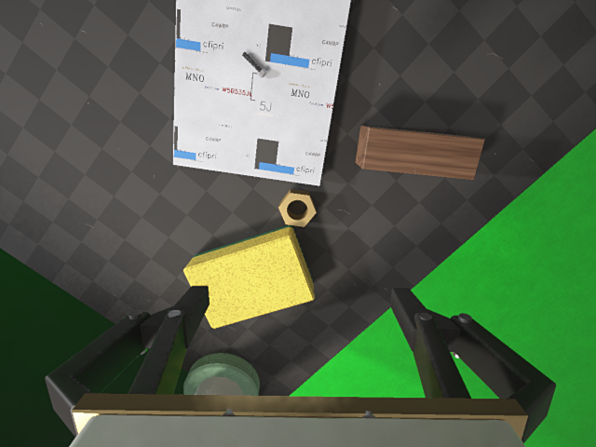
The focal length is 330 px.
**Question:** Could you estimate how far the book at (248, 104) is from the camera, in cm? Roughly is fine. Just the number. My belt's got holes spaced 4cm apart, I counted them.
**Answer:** 29

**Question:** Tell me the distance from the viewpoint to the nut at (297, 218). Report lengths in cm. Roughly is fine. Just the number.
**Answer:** 33

